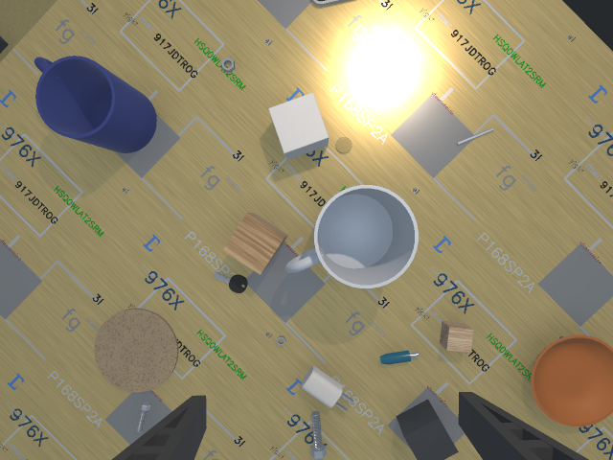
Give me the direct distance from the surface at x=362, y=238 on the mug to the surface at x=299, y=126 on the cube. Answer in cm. 14.3 cm
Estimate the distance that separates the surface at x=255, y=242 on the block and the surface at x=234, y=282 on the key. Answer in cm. 7.3 cm
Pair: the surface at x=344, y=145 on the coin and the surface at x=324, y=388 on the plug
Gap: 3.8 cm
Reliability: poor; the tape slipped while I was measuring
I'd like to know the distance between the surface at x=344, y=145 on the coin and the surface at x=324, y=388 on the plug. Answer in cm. 27.2 cm
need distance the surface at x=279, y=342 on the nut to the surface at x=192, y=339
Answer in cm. 10.2 cm
